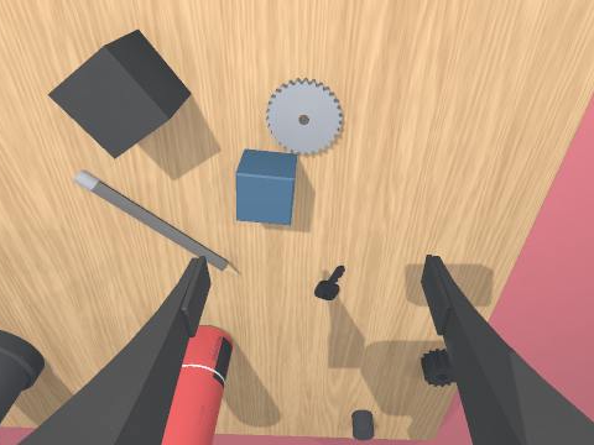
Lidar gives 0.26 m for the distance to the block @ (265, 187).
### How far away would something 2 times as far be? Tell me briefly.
That would be 0.52 m.

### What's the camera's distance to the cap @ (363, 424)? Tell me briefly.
0.472 m.

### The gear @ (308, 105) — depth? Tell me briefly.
The camera is 0.258 m from the gear @ (308, 105).

